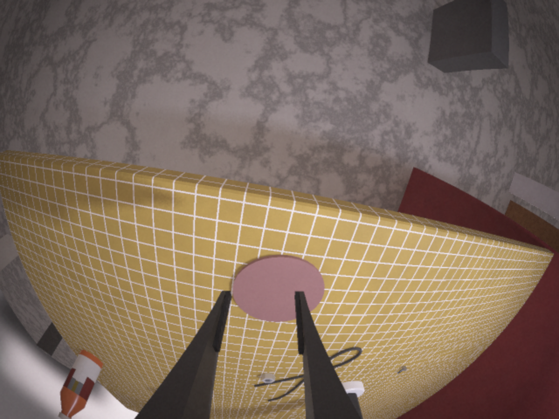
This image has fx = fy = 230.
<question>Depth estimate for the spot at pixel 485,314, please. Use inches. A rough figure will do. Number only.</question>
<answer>12</answer>
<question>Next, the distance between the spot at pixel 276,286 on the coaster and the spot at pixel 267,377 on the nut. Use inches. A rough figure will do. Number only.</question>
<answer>8</answer>
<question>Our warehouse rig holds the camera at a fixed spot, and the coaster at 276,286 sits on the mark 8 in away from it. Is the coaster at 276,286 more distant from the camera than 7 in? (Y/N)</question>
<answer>Y</answer>
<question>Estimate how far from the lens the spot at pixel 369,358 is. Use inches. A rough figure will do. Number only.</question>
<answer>11</answer>
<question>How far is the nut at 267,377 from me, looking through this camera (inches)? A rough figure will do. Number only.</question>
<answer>11</answer>
